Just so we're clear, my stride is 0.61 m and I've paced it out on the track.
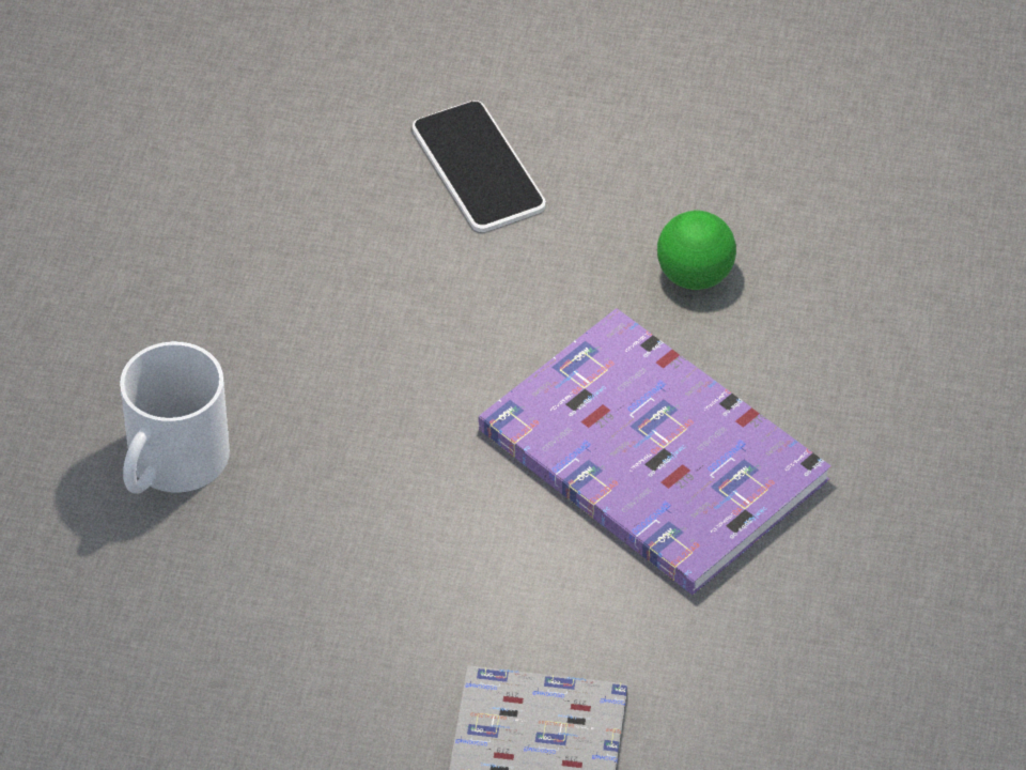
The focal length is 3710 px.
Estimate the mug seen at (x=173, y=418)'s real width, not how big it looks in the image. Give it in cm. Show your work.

Distance from the camera ≈ 294.0 cm
Edge pixels: (124, 419), (226, 415)
Span in the image = √((226 - 124)² + (419 - 415)²) = 102 px
True span = distance from the camera × span in the image / focal length = 294.0 × 102 / 3710 = 8.1 cm
